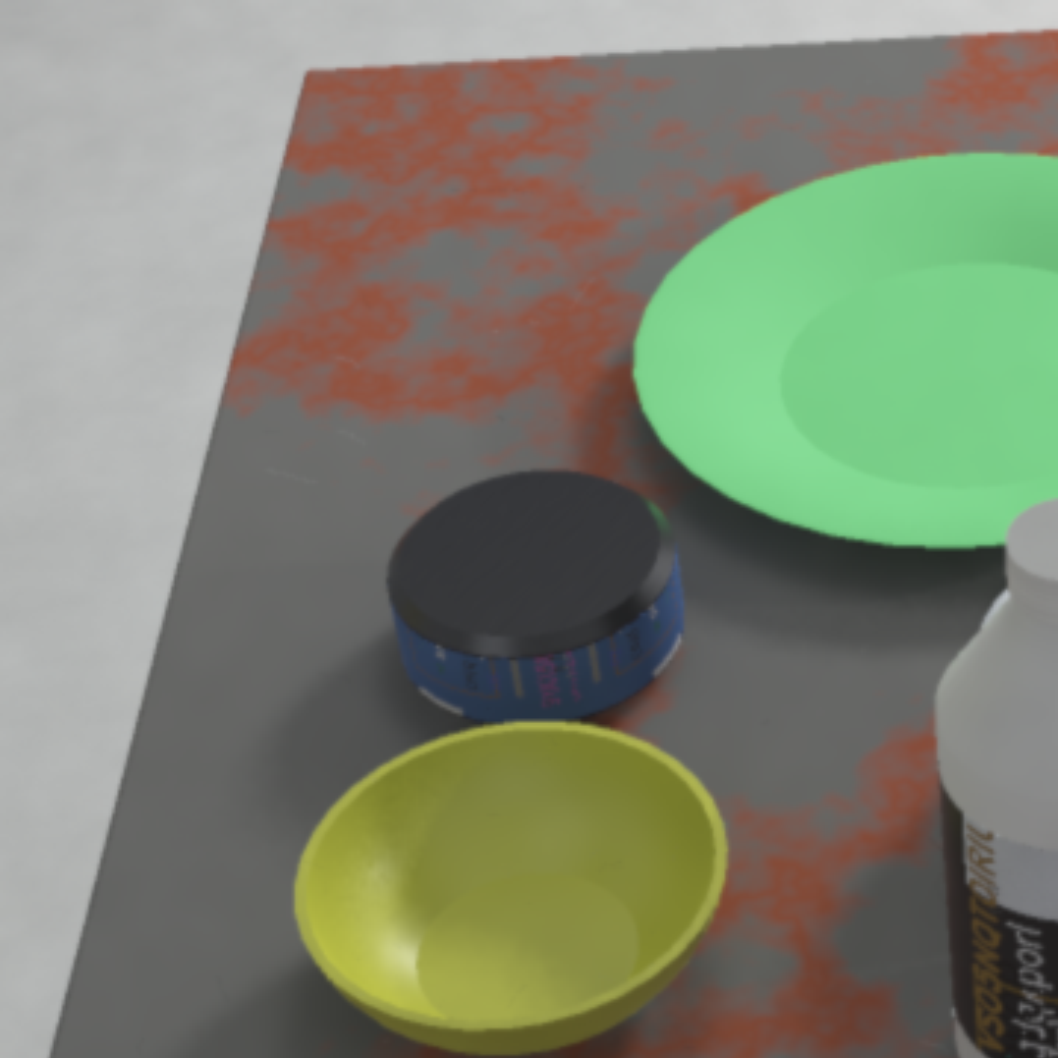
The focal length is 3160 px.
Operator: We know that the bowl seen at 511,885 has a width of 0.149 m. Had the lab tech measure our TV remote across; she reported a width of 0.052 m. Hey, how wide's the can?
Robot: 0.112 m.
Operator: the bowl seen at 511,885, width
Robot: 0.149 m.
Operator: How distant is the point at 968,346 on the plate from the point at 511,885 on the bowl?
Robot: 0.369 m.
